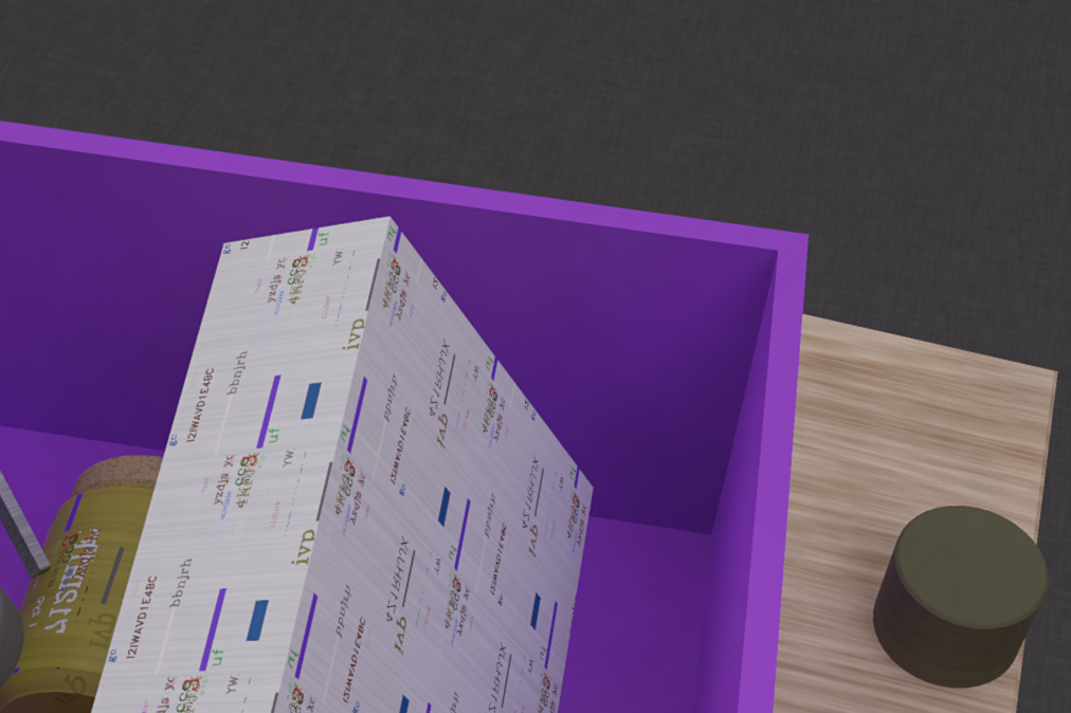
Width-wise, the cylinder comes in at 5.8 cm.
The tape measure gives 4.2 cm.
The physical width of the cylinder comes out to 4.2 cm.
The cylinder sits 55.3 cm from the camera.
